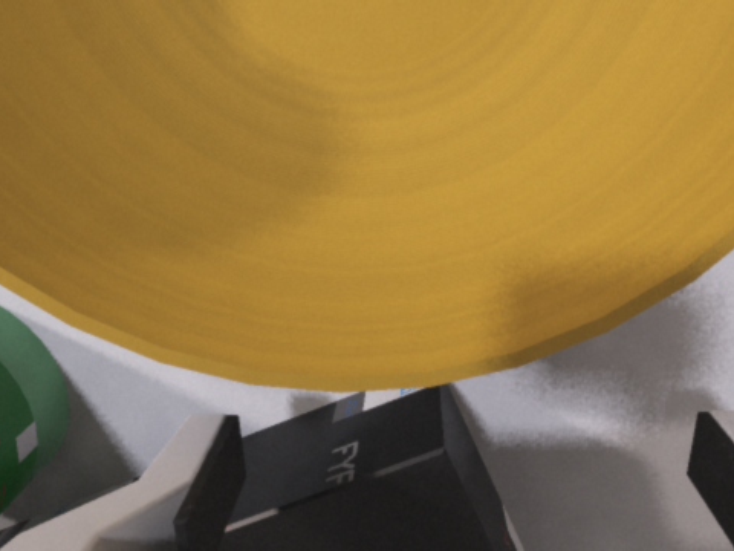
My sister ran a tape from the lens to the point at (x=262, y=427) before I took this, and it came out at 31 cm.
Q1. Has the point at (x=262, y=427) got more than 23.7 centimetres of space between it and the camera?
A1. yes

